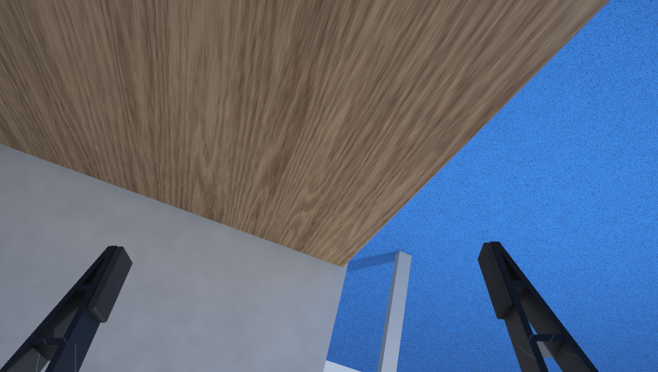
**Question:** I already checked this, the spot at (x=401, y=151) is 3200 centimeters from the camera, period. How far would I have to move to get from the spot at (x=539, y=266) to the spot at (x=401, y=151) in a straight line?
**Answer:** 167.6 centimeters

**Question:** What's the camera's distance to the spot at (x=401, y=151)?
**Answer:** I think there's been a mix-up: it looks like 45 centimeters, not 3200 centimeters.

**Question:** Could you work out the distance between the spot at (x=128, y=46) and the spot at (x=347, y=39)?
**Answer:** 23.8 centimeters

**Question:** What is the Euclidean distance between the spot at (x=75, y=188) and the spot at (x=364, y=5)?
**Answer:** 60.3 centimeters

